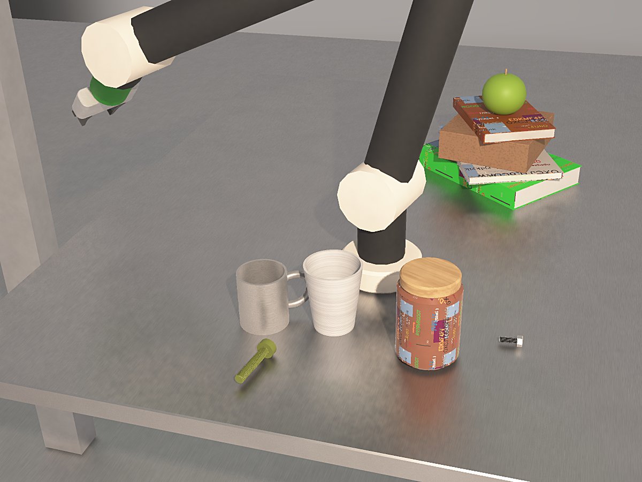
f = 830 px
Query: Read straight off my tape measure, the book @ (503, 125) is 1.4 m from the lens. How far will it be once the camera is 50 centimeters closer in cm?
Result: 90 centimeters
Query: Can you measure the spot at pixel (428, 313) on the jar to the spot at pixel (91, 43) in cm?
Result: around 57.5 centimeters
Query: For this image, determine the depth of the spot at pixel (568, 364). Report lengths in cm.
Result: around 101.9 centimeters
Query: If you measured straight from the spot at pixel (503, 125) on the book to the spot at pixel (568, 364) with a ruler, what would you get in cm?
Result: around 51.5 centimeters
